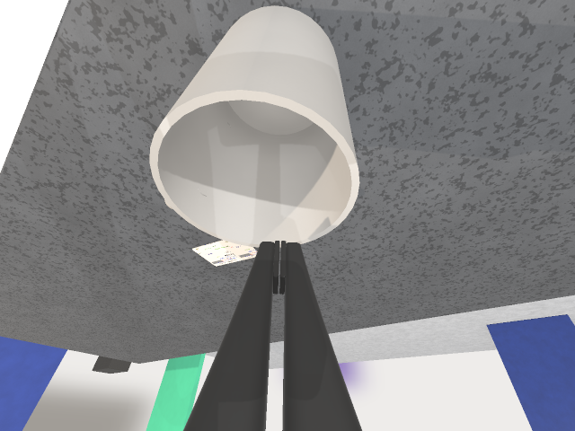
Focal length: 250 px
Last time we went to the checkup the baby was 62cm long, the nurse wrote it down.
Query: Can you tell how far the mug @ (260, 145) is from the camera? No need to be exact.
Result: around 19cm
